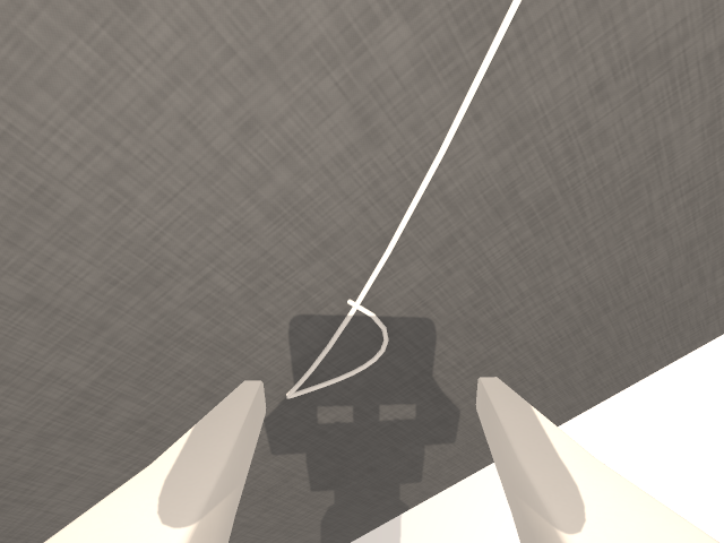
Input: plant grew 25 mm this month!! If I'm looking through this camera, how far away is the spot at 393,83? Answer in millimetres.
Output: 185
